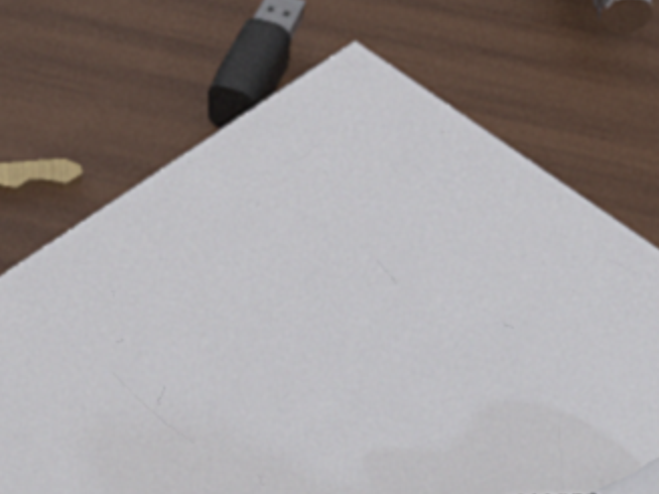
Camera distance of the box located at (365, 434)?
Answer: 19.6 cm.
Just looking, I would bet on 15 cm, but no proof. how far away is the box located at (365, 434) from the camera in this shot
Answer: 19.6 cm.
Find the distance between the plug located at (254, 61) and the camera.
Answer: 25.9 cm.
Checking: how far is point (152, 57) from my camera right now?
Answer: 27.7 cm.
